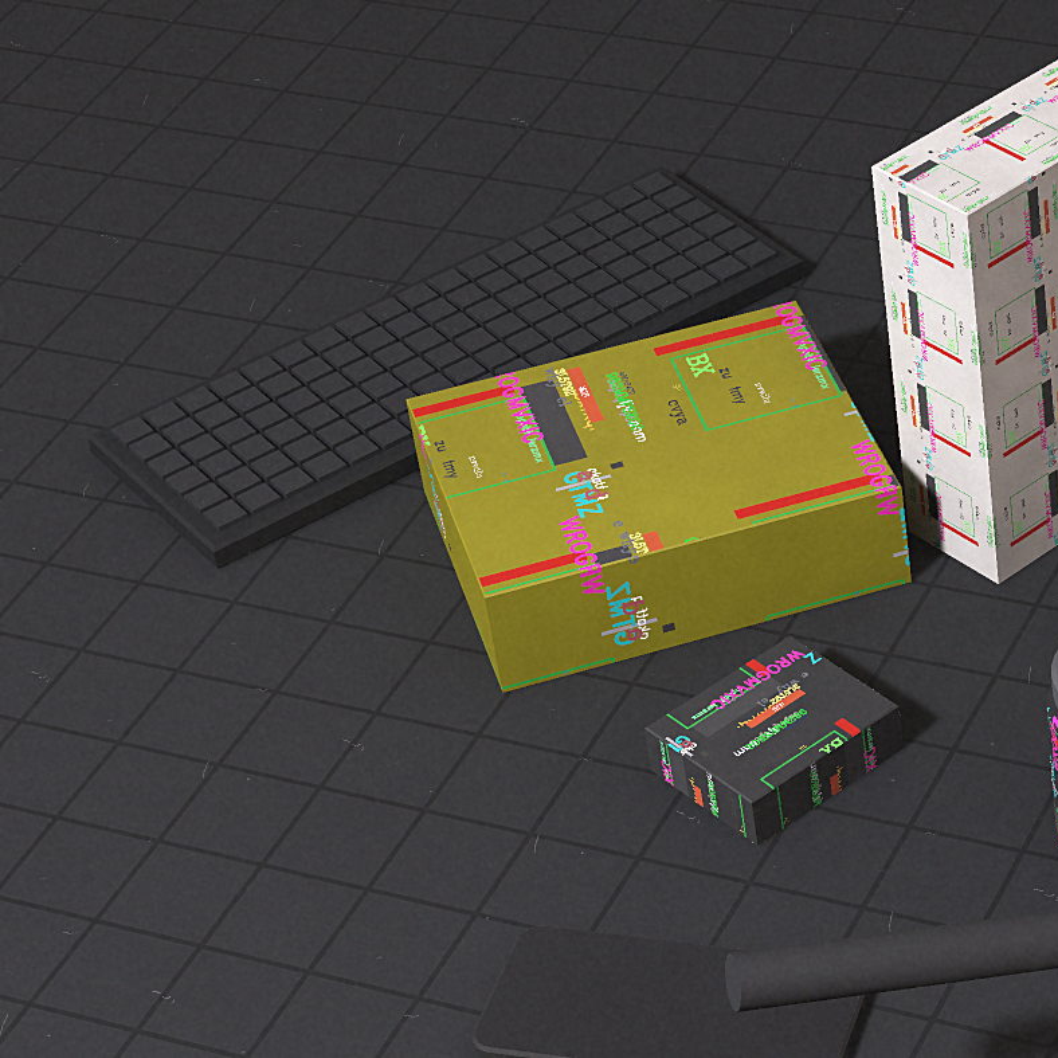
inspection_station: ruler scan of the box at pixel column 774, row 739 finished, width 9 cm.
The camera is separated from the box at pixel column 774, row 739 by 161 cm.
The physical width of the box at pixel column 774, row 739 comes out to 9 cm.
